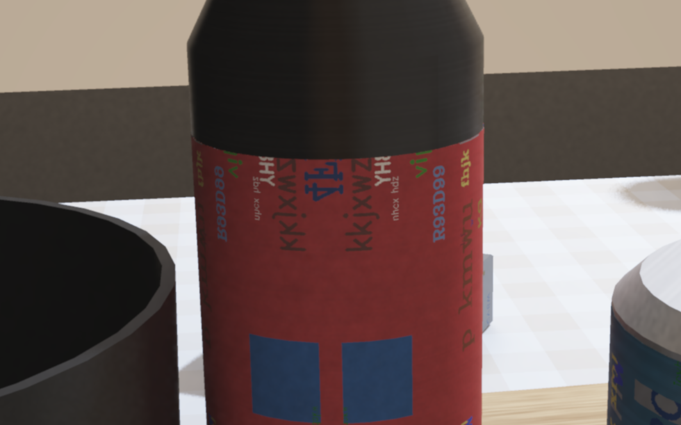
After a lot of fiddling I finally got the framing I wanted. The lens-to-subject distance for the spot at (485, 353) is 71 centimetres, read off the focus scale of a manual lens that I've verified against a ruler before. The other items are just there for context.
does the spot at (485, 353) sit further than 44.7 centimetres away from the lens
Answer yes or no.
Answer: yes
